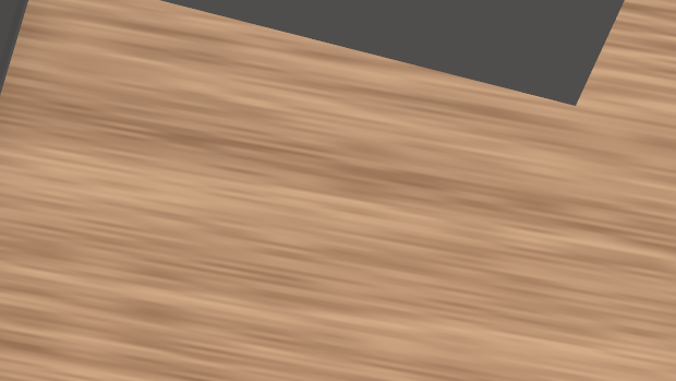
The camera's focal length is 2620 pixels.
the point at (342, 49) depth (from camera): 88.3 centimetres
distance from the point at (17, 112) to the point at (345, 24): 19.8 centimetres
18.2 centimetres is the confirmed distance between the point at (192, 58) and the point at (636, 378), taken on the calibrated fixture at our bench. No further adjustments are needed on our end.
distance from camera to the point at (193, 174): 87 centimetres
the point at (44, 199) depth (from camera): 86.5 centimetres
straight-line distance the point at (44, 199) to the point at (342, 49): 11.3 centimetres
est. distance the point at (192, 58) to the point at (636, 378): 18.2 centimetres
